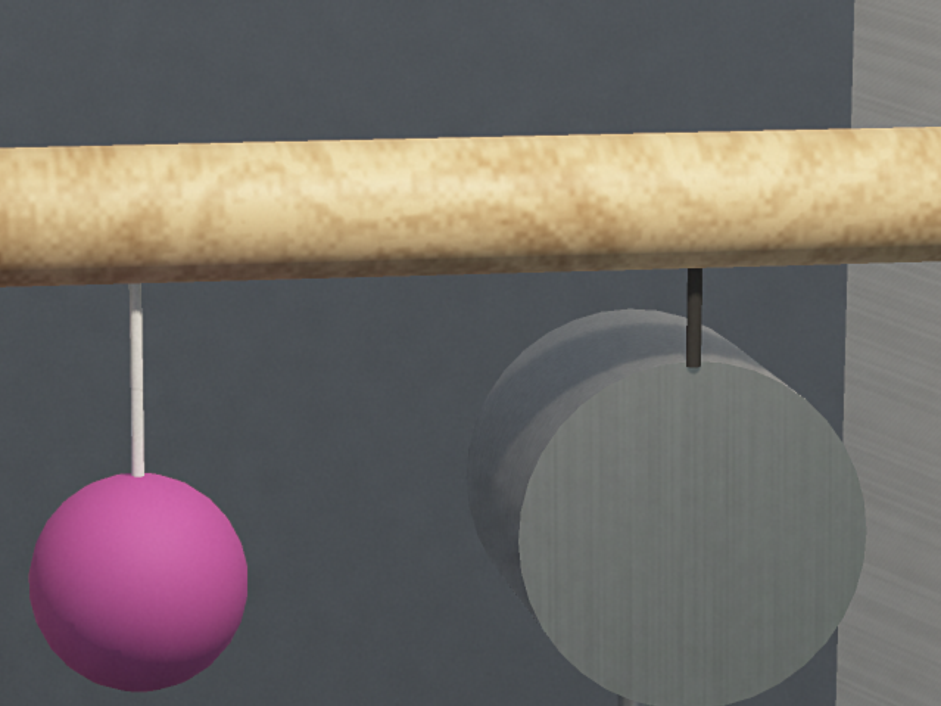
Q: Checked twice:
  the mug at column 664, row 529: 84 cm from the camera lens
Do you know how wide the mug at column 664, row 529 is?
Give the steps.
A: Distance from the camera ≈ 84.0 cm (as stated)
Edges: (539, 625), (847, 455)
Size in pixels = √((847 - 539)² + (625 - 455)²) = 352 px
Focal length ≈ 5250 px
Physical size = distance from the camera × size in pixels / focal length = 84.0 × 352 / 5250 = 5.6 cm
